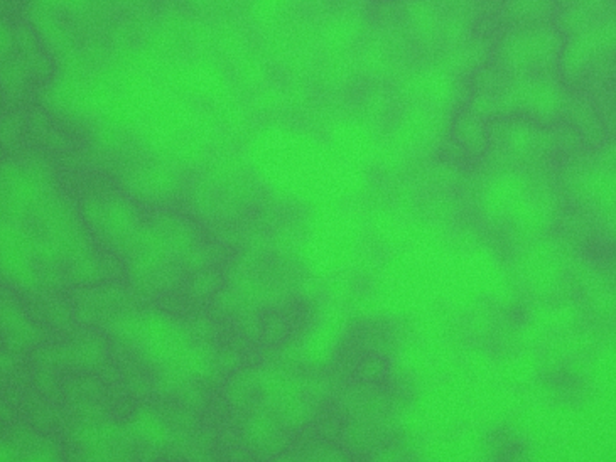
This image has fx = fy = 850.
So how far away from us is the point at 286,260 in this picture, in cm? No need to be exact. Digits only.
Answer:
16
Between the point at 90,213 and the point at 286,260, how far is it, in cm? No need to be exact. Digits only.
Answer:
4
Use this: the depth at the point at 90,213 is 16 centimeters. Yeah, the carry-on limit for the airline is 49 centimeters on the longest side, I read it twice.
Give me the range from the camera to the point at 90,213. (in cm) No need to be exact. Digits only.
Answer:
16
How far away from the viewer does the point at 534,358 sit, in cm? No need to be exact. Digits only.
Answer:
16
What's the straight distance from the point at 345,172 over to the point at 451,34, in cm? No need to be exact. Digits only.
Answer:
3
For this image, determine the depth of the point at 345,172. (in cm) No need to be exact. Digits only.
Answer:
15
